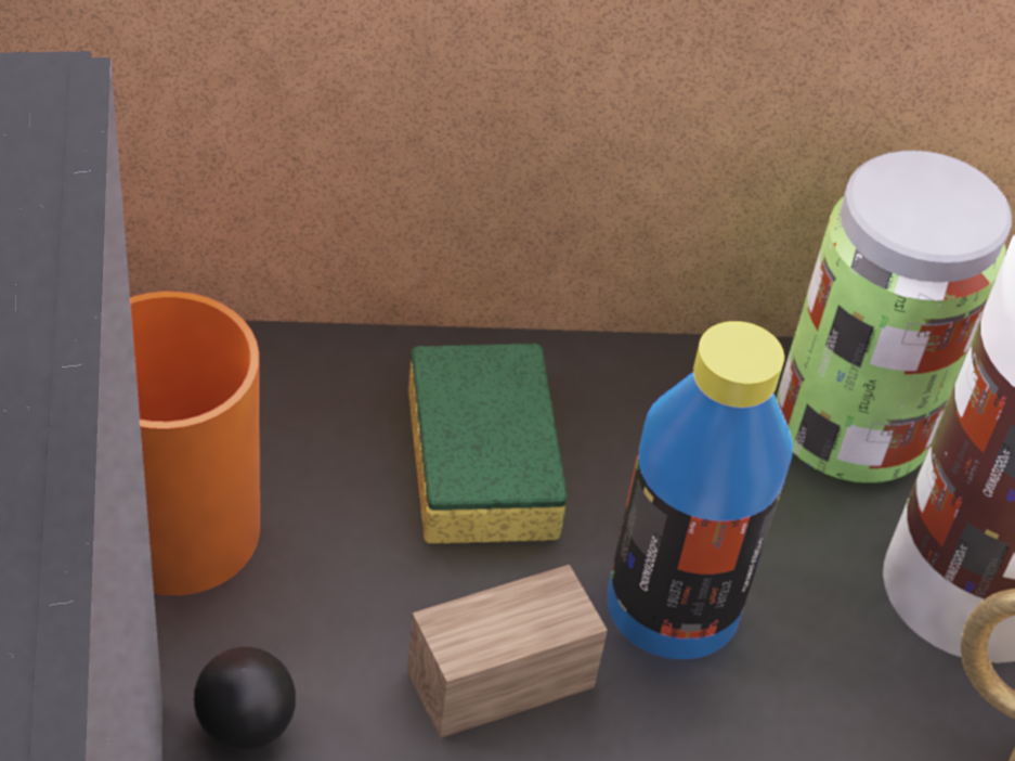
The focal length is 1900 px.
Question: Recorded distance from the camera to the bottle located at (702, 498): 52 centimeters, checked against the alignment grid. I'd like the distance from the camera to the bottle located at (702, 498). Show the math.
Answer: Distance = 52.0 cm (given)
There's nothing to calculate: the depth is 52.0 cm.
